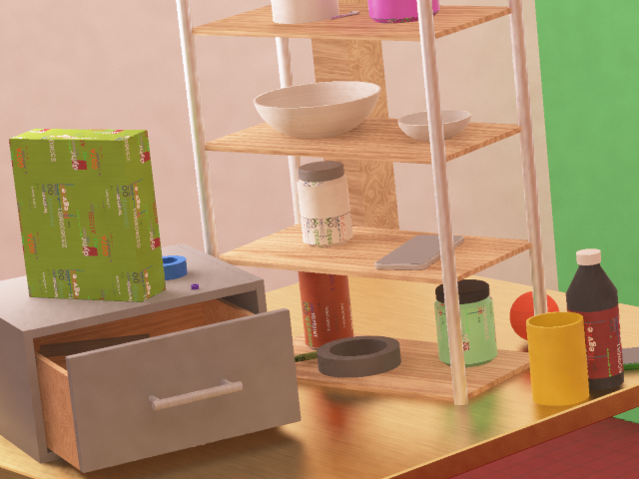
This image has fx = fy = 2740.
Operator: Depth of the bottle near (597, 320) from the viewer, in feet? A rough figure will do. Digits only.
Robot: 11
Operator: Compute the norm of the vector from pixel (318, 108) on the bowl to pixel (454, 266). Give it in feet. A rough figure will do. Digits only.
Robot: 1
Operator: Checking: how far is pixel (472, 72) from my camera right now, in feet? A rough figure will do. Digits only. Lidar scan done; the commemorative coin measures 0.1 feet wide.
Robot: 19
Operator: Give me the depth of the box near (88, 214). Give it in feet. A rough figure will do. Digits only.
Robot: 11
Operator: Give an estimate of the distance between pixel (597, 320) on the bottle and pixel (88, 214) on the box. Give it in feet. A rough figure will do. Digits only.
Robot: 2
